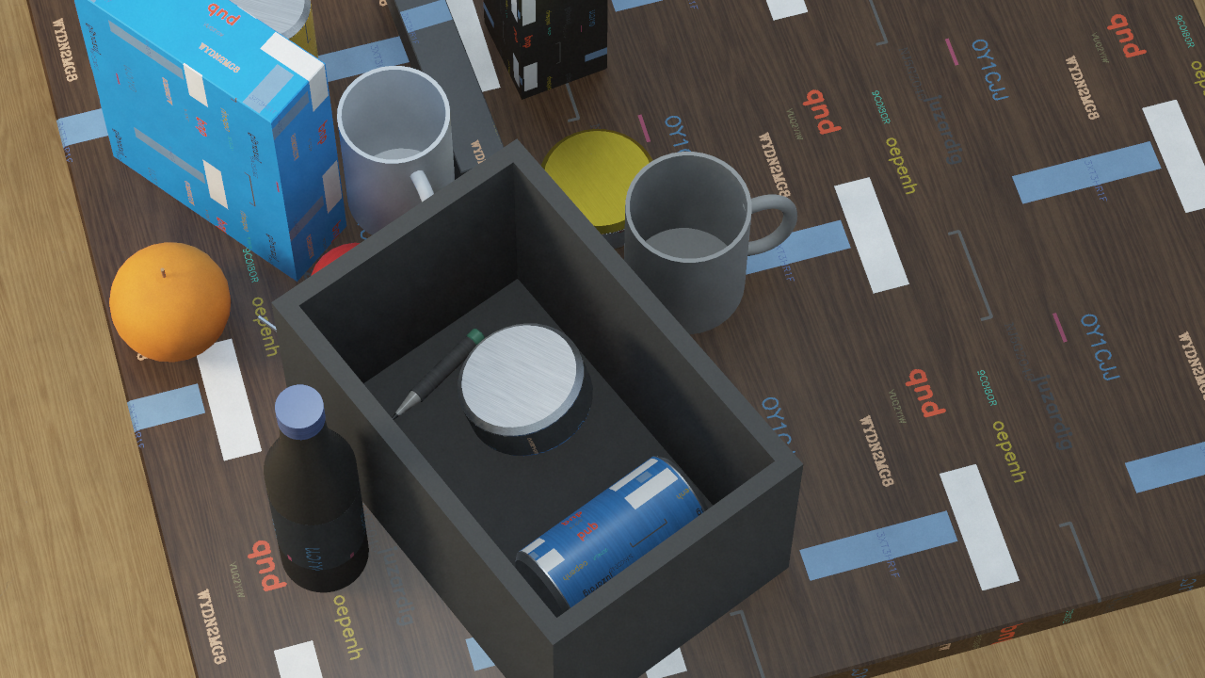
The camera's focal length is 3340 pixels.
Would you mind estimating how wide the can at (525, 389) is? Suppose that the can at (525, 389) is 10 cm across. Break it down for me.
Physical size ~ 10.0 cm (given)
There's nothing to calculate: the width is 10.0 cm.
